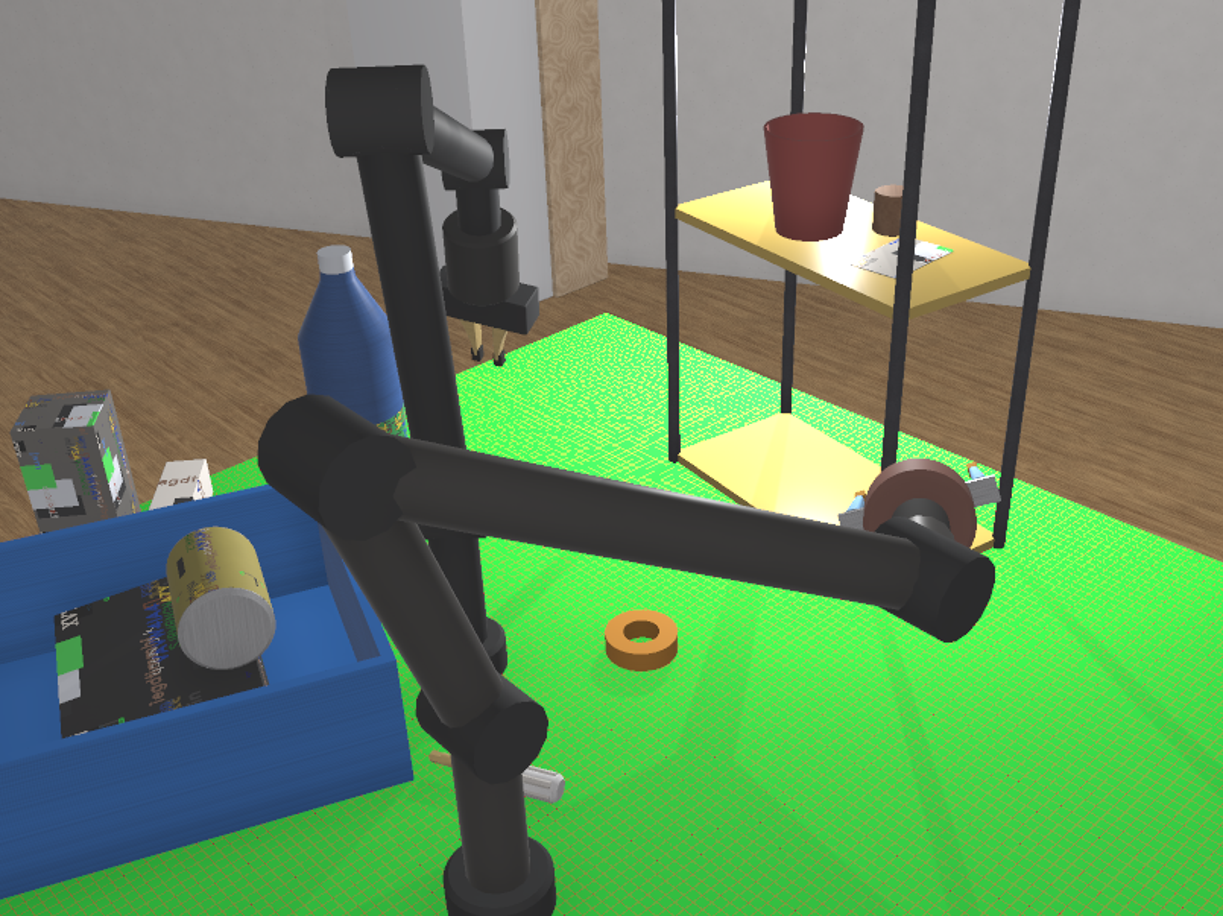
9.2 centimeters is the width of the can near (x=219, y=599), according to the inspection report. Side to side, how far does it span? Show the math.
Real size = 9.2 cm (your figure)
So the width is 9.2 cm.
